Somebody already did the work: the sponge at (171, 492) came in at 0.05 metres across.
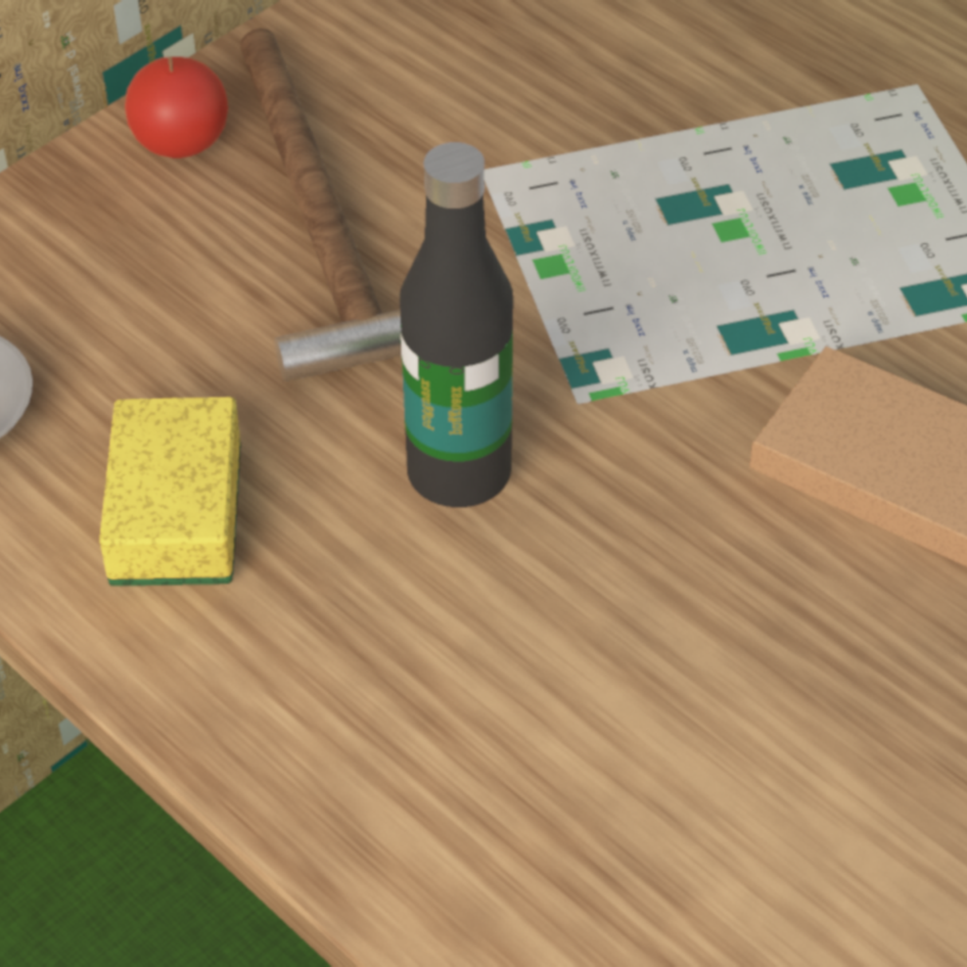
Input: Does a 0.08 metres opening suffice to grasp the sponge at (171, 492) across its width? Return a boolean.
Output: True
